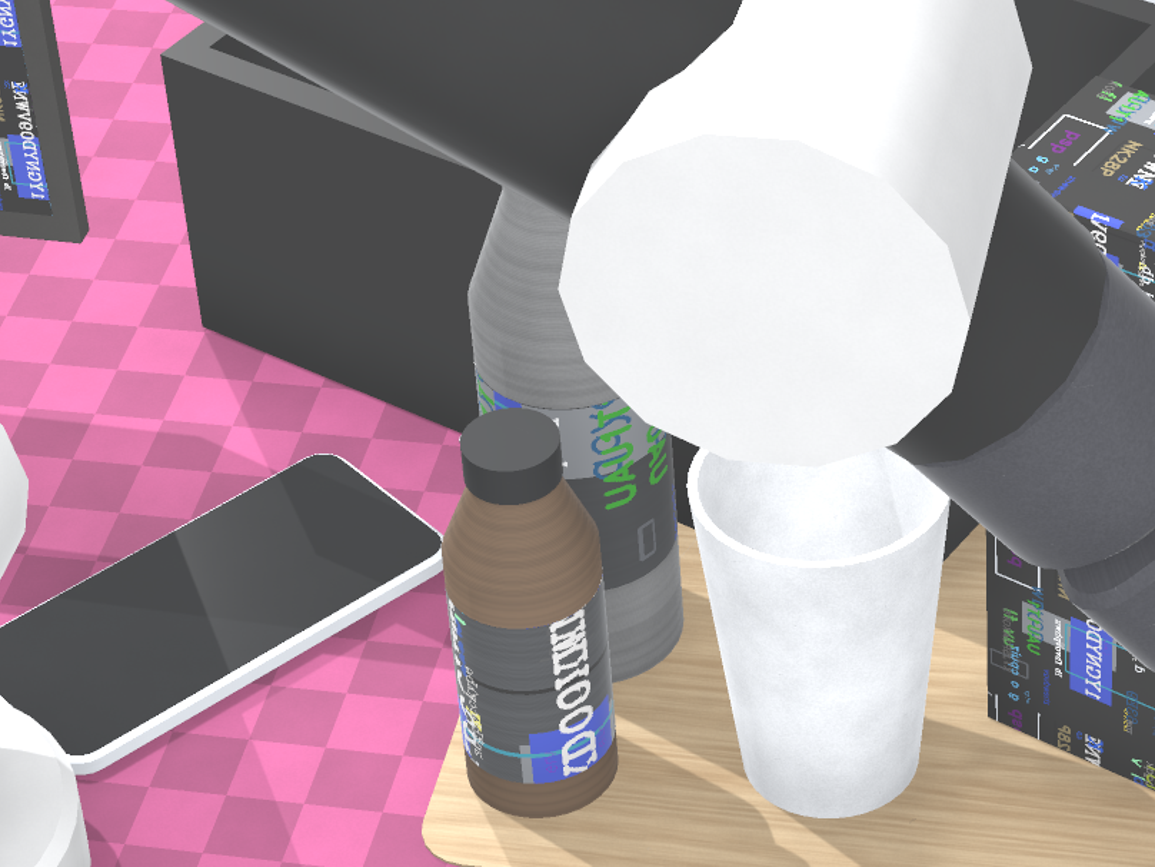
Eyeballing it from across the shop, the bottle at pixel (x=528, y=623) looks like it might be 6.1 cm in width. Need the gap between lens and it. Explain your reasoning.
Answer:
True size ≈ 4.7 cm
Edges: (449, 620), (604, 605)
Apparent size = √((604 − 449)² + (620 − 605)²) = 156 px
Focal length ≈ 3980 px
Distance = focal length × true size ÷ apparent size = 3980 × 4.7 ÷ 156 = 119.9 cm
